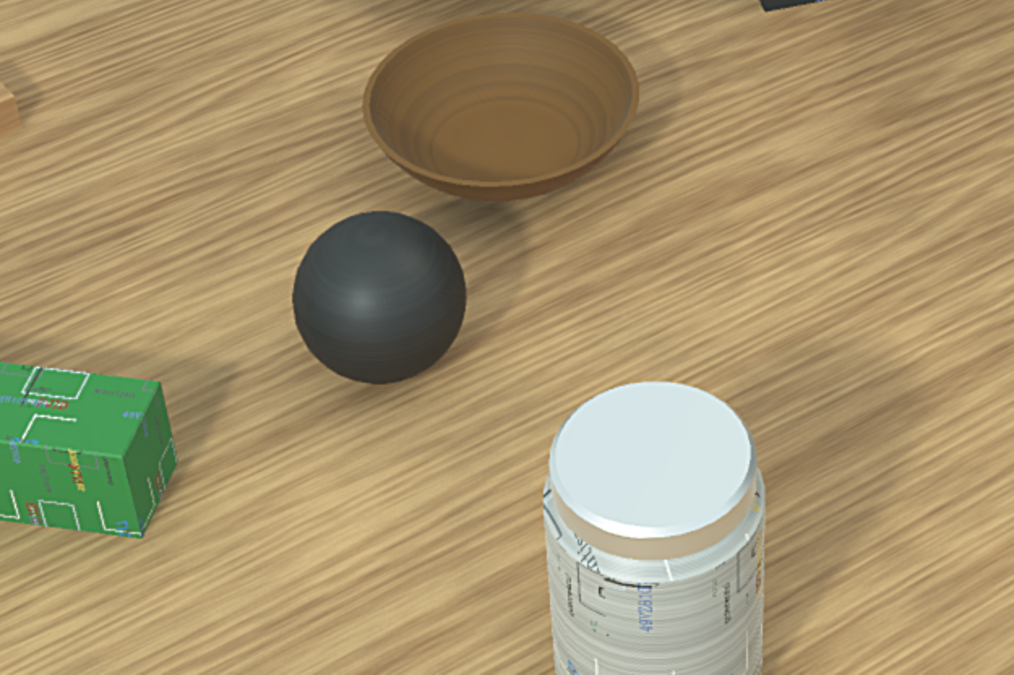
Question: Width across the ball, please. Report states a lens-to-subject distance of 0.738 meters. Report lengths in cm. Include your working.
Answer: Distance: about 73.8 cm (your figure)
Opposite edges: (318, 358), (441, 236)
Size in pixels = sqrt((441 - 318)^2 + (358 - 236)^2) = 173 px
Focal length: about 2300 px
Physical size = distance * size in pixels / focal length = 73.8 * 173 / 2300 = 5.6 cm
